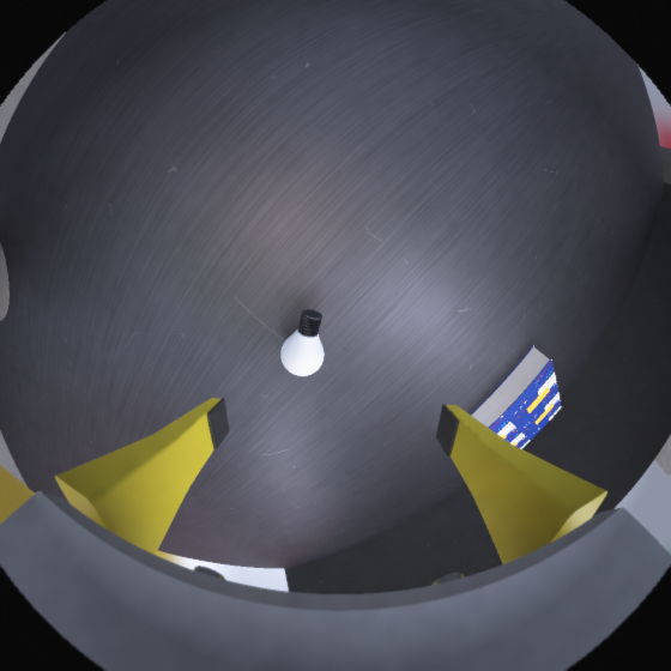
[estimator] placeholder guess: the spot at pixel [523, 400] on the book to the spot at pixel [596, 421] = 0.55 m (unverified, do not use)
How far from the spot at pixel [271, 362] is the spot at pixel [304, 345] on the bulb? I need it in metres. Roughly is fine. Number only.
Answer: 0.04
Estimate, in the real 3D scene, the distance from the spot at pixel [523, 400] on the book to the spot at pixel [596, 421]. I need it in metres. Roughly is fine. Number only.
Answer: 0.31
